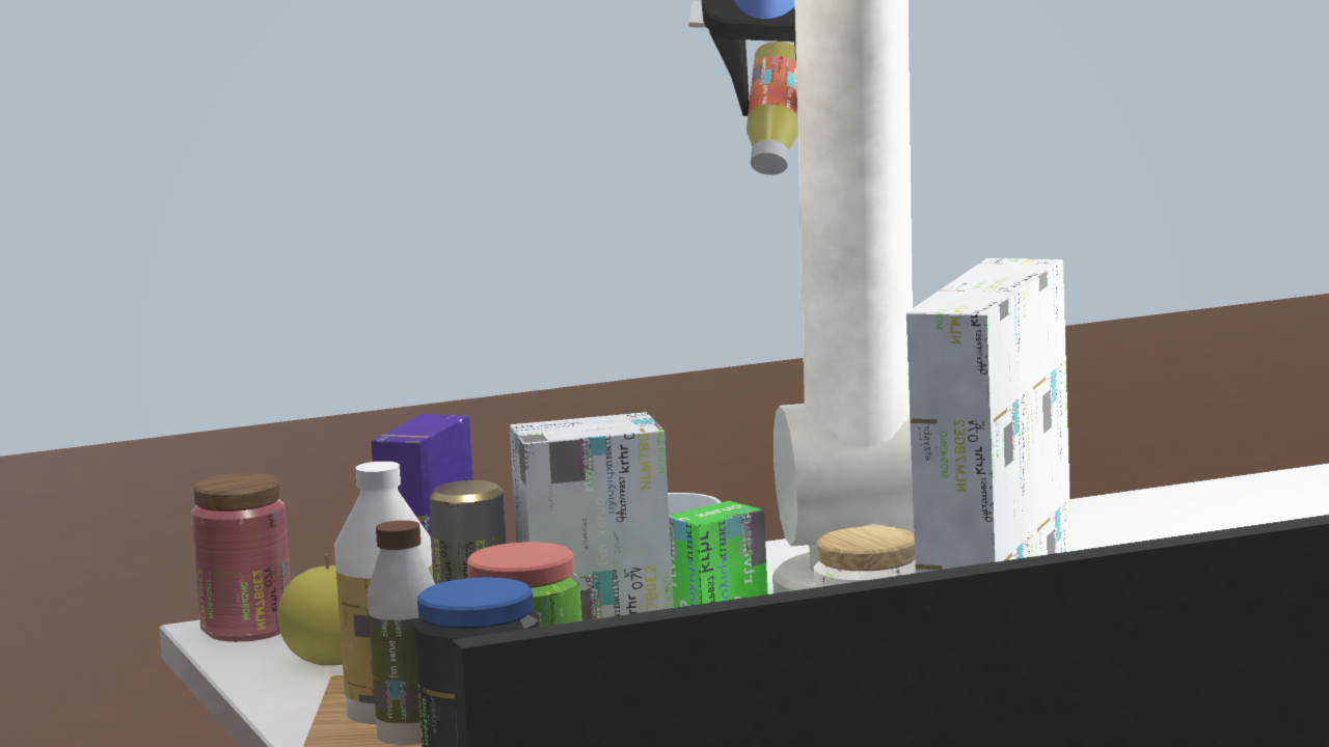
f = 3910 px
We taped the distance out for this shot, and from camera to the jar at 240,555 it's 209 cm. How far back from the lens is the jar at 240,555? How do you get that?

Depth = 209.0 cm (your figure)
No estimate is needed, so the answer is 209.0 cm.
